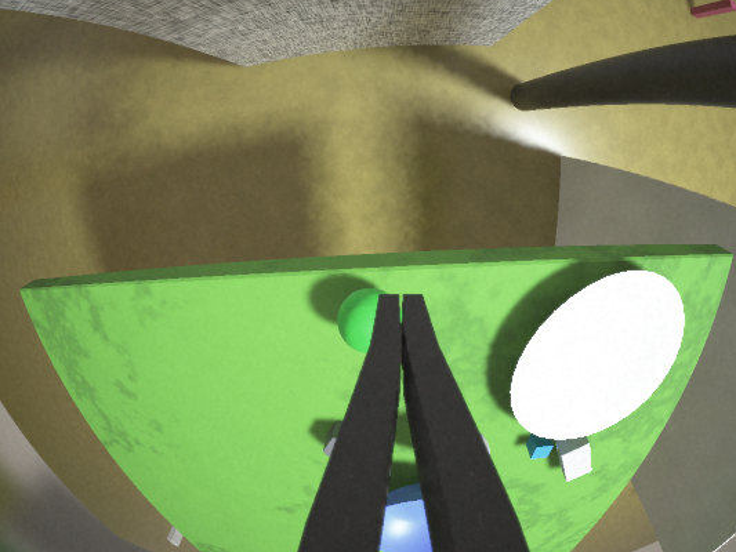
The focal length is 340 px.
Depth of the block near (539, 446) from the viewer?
25.5 cm.
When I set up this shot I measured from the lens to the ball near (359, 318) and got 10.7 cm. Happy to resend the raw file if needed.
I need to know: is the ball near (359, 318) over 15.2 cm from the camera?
Nope.
